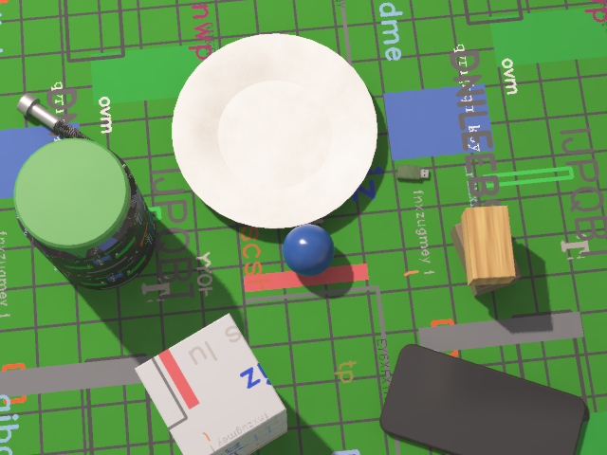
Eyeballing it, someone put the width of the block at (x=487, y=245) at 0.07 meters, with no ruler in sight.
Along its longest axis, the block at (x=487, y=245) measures 0.06 meters.
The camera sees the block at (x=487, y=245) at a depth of 0.88 meters.
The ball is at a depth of 0.9 meters.
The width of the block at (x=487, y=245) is 0.04 meters.
